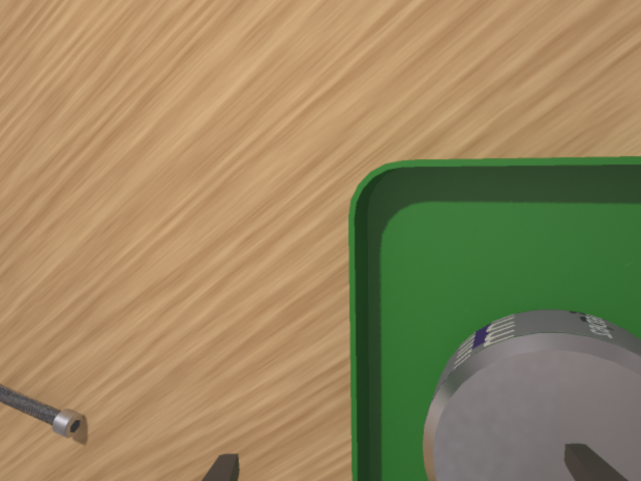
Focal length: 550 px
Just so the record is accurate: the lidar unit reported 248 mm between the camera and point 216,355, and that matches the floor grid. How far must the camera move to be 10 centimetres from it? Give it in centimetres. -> 14.8 centimetres.
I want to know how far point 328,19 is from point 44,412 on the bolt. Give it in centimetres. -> 22.9 centimetres.
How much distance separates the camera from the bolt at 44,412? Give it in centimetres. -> 27.7 centimetres.
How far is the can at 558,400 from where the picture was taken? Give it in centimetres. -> 16.4 centimetres.
